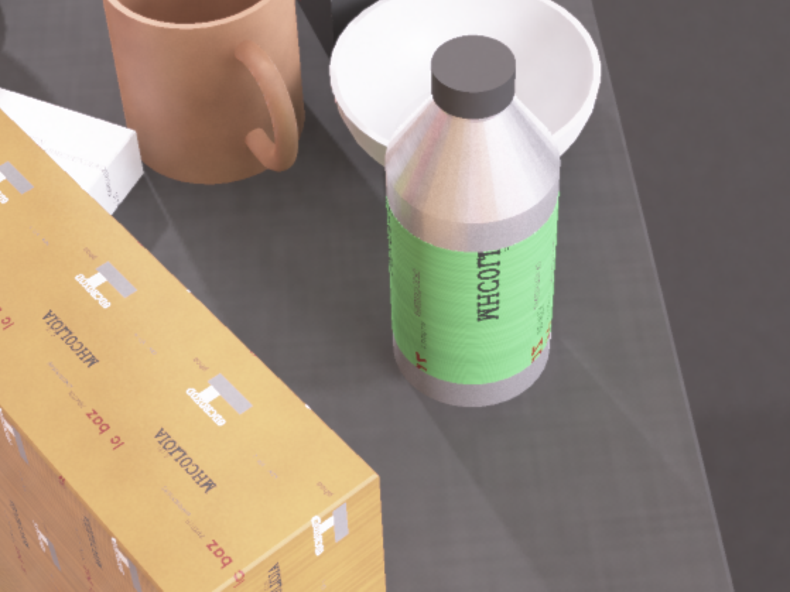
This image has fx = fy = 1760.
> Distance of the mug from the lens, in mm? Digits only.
745
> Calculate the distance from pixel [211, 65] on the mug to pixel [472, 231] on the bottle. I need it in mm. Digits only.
170
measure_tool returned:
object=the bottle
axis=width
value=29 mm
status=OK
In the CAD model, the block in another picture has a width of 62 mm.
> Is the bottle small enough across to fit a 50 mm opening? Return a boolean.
True
